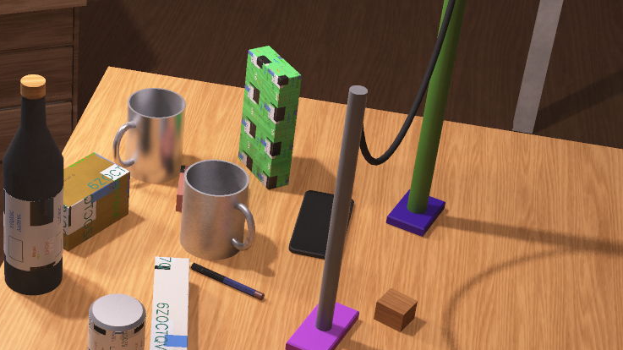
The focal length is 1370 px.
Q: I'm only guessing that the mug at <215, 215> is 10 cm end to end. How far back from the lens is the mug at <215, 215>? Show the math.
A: Actual span ≈ 13.7 cm
Endpoints: (217, 160), (217, 259)
Span in the image = 259 − 160 = 99 px
Depth = focal length × actual span / span in the image = 1370 × 13.7 / 99 = 189.6 cm
